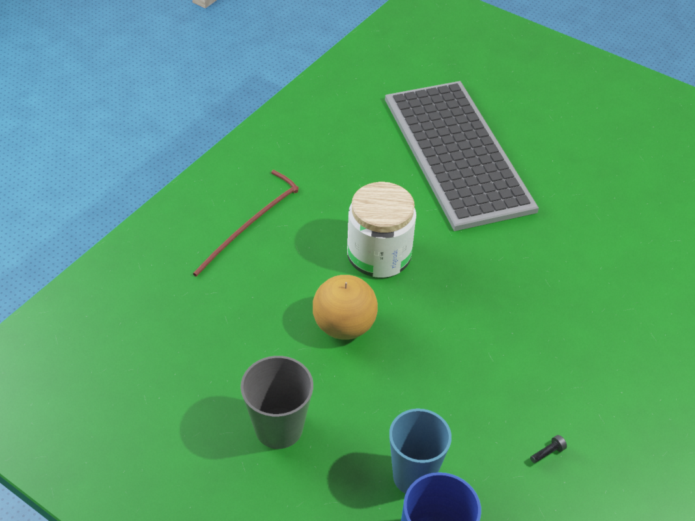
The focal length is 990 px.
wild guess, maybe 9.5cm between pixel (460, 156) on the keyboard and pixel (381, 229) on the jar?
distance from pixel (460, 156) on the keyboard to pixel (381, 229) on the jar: 27.4cm
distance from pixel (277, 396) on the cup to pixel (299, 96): 59.3cm
